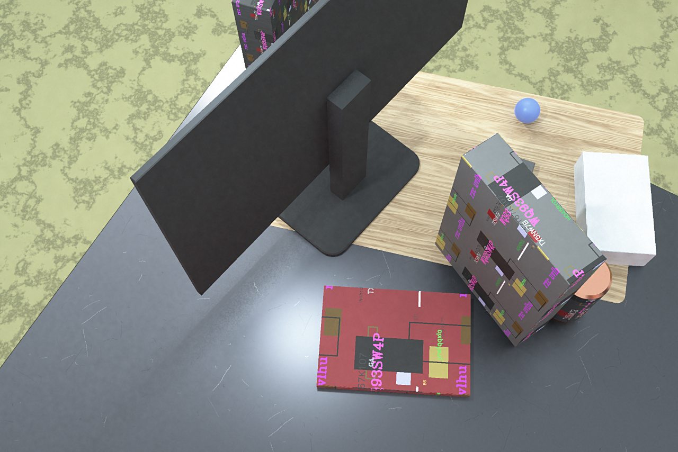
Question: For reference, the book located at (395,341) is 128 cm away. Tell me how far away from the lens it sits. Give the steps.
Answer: Distance from the camera ≈ 128.0 cm (your figure)
So the depth is 128.0 cm.
